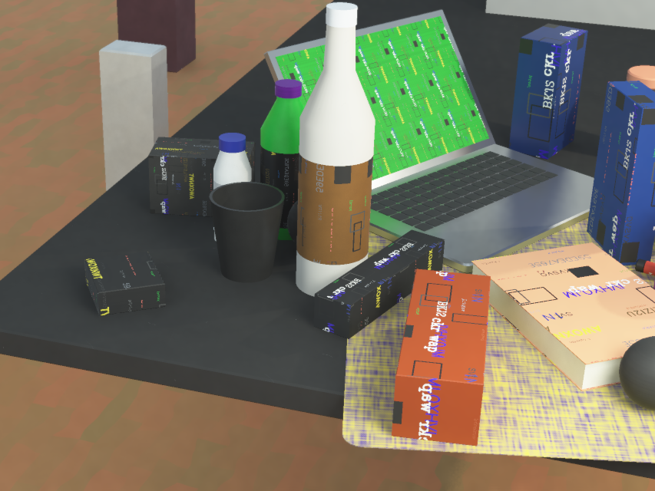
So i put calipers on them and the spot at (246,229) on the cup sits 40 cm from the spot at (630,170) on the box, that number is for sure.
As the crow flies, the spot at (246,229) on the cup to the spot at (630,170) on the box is 40 cm.
